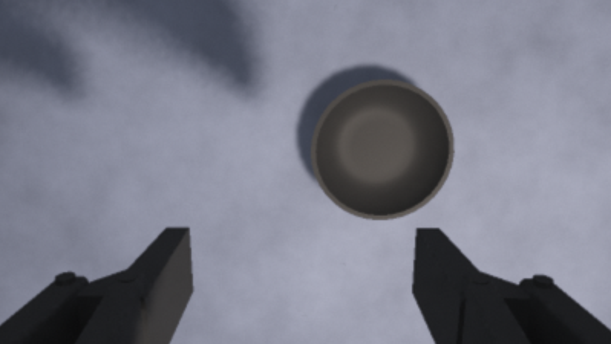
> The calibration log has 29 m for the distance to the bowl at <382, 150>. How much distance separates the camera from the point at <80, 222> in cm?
30.6 centimeters
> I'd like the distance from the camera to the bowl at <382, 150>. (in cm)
I think there's been a mix-up: it looks like 29.3 centimeters, not 29 m.
